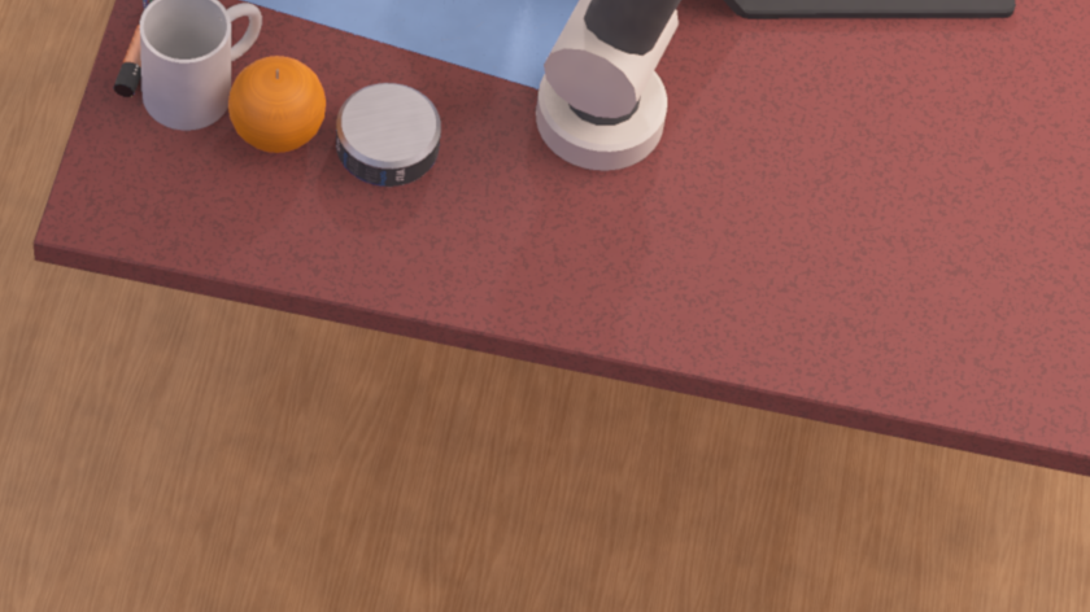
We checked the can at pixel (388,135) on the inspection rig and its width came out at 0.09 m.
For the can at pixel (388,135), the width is 0.09 m.
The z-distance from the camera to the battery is 2.84 m.
